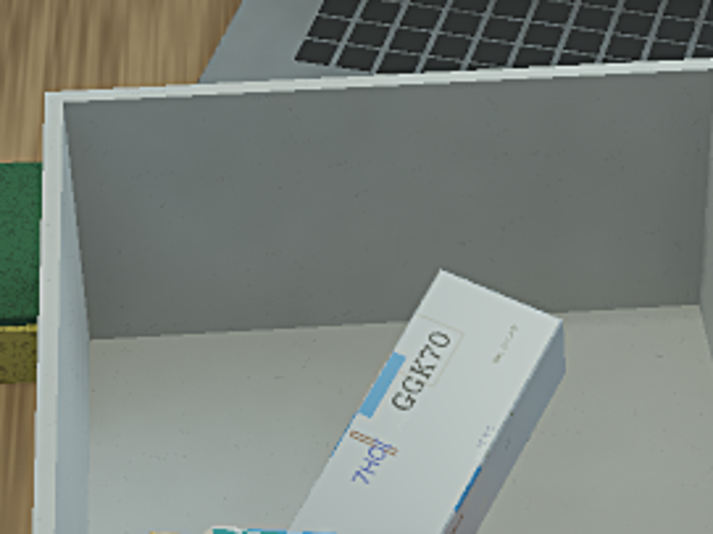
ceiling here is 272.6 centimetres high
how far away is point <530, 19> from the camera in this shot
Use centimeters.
132.6
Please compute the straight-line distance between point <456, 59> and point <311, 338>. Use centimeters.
19
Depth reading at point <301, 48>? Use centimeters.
131
